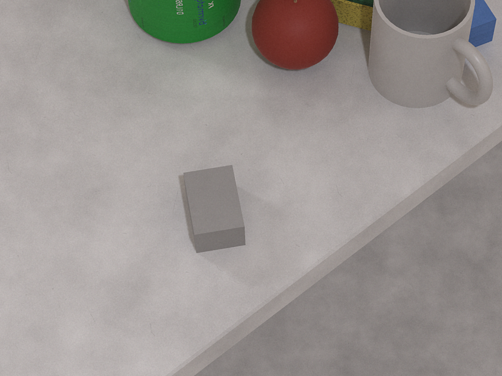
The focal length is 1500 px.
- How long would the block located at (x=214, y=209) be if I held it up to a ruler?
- 5.7 centimeters
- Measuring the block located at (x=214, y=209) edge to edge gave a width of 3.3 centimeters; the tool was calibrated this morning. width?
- 3.3 centimeters
